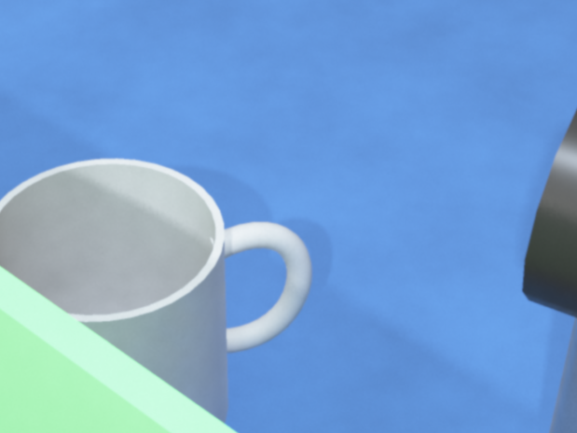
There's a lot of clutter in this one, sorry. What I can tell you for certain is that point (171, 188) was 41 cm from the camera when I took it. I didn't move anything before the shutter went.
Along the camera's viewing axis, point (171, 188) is 41 cm out.
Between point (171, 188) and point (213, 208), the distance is 2.2 cm.
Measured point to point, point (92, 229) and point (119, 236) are 0.9 cm apart.
